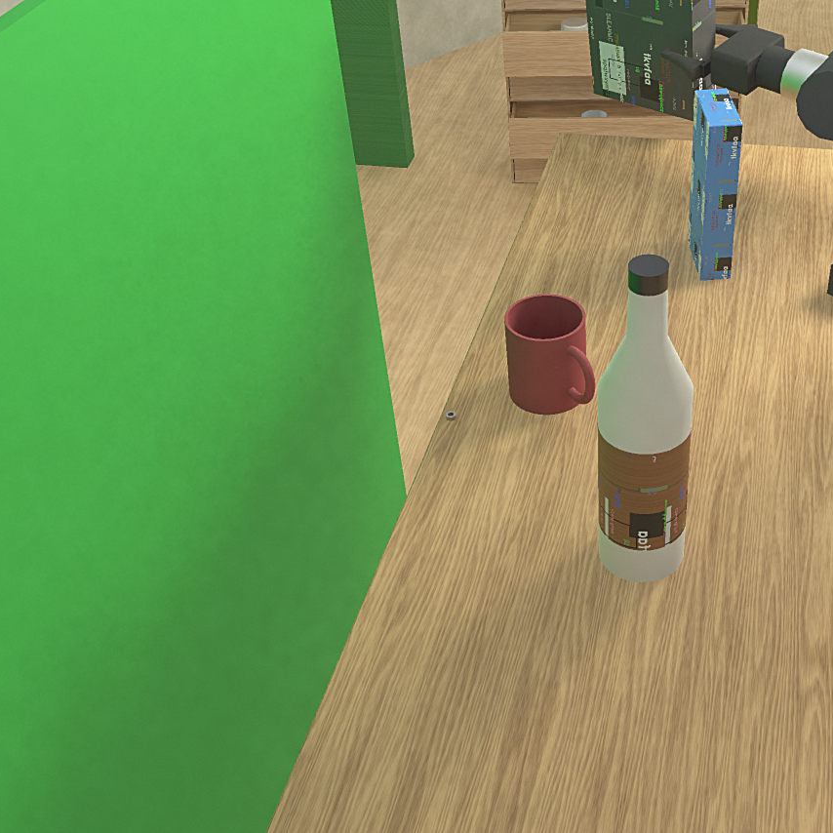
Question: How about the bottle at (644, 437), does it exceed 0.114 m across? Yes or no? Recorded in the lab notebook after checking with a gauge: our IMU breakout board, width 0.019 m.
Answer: no

